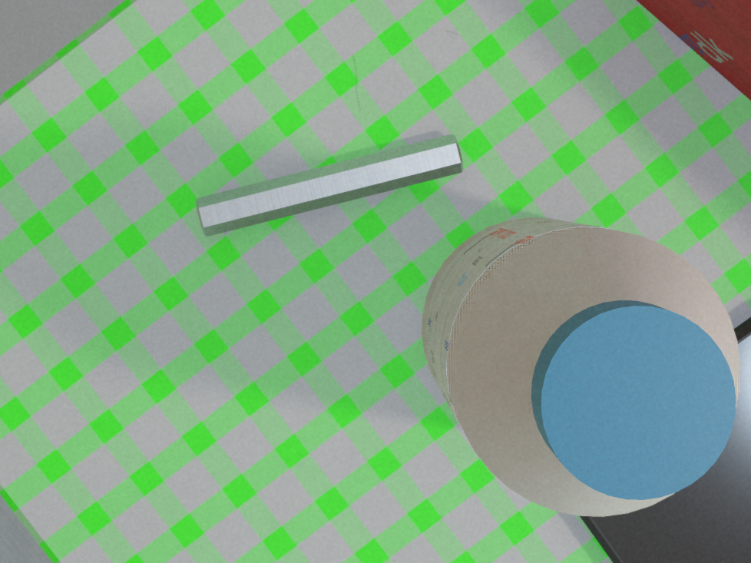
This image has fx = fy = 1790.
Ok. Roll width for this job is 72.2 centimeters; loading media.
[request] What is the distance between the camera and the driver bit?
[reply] The z-distance from the camera to the driver bit is 40.3 centimeters.
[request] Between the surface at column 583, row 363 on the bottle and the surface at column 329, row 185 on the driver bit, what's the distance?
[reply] The straight-line distance between the surface at column 583, row 363 on the bottle and the surface at column 329, row 185 on the driver bit is 13.8 centimeters.
